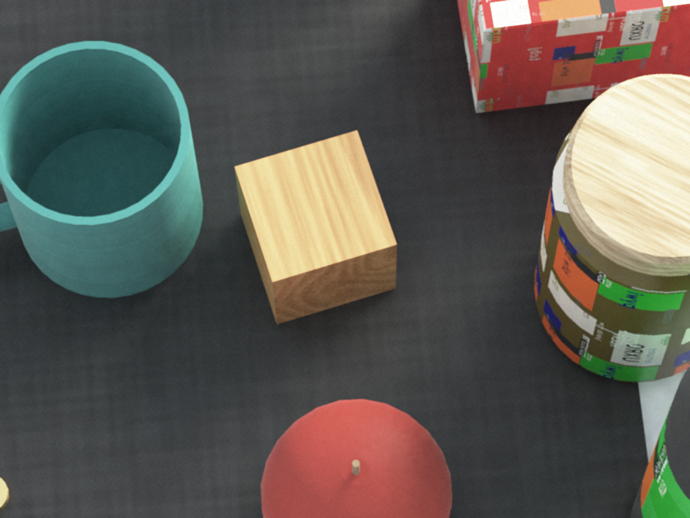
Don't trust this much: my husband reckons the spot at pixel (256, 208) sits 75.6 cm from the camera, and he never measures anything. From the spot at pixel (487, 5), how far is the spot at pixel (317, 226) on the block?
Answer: 10 cm
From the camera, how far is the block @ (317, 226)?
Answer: 90.5 cm
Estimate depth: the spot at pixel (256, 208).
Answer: 90.7 cm
